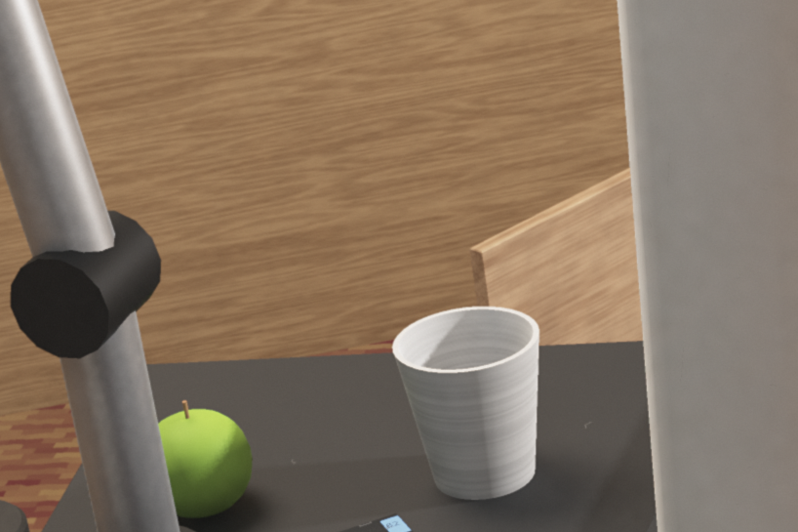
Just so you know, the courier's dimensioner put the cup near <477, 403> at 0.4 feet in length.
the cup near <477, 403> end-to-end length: 0.4 feet.
